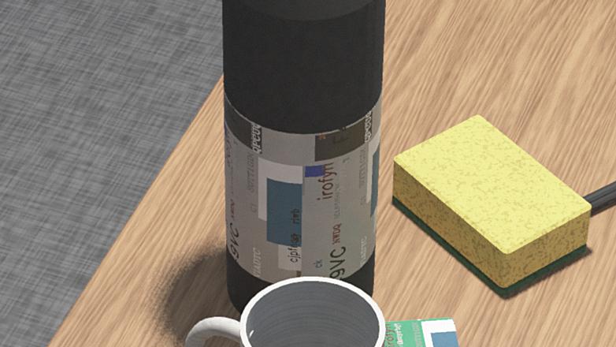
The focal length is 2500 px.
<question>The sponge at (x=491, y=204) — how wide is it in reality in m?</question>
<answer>0.08</answer>
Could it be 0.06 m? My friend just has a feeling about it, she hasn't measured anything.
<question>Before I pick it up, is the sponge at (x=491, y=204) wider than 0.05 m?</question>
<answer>Yes</answer>
